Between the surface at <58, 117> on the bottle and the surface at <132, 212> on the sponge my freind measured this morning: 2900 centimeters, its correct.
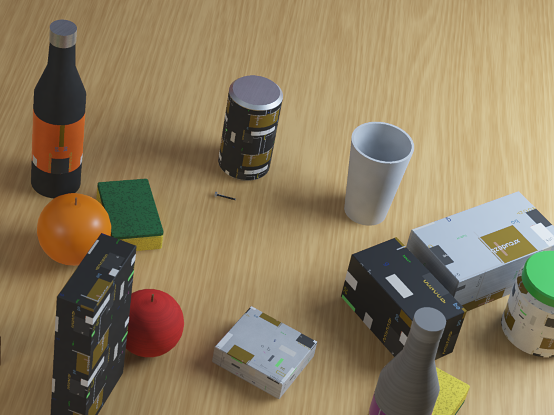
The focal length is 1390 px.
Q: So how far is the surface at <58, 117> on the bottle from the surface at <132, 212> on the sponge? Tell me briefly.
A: 2900 centimeters can't be right. It looks like about 14 centimeters.
